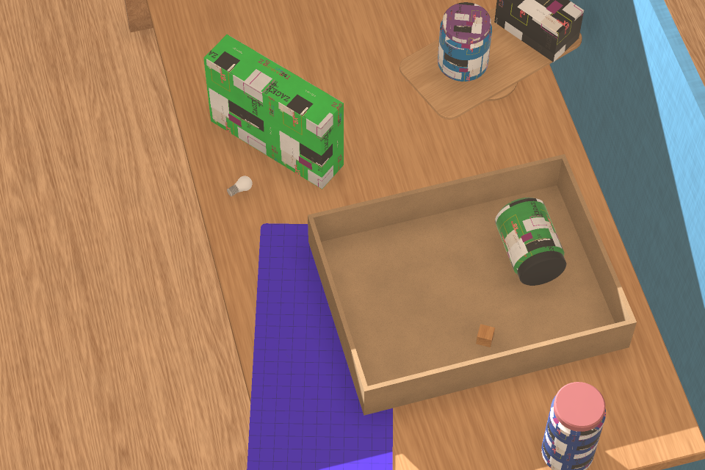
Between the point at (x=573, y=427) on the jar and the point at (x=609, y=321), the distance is 1 ft.
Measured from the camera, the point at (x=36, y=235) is 11 ft away.
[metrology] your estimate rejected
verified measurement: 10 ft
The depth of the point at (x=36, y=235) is 10 ft.
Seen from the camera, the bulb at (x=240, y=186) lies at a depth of 8 ft.
